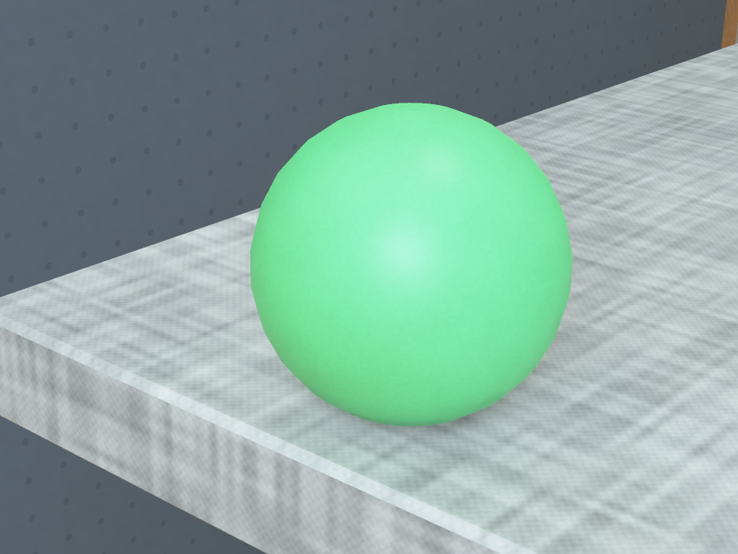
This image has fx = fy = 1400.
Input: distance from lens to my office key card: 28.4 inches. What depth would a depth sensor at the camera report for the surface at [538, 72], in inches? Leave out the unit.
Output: 41
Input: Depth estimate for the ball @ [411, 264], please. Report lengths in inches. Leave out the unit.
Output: 10.2
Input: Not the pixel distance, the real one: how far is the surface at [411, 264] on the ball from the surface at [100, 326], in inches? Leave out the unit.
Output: 4.4
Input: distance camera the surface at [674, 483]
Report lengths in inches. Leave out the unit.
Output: 10.9
